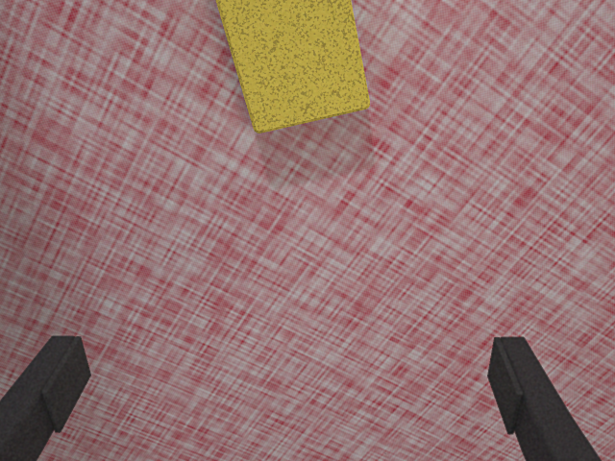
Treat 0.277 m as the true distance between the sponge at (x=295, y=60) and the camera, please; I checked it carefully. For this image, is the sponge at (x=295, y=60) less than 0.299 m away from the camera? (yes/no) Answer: Yes
